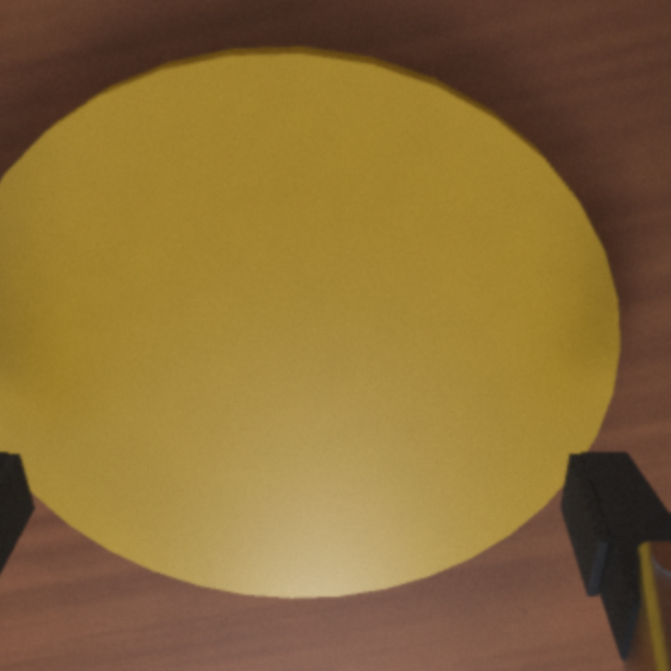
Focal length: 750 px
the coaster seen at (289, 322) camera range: 11.1 centimeters
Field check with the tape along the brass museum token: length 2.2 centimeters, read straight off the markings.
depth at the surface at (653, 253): 10.8 centimeters
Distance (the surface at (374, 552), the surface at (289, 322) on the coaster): 5.1 centimeters
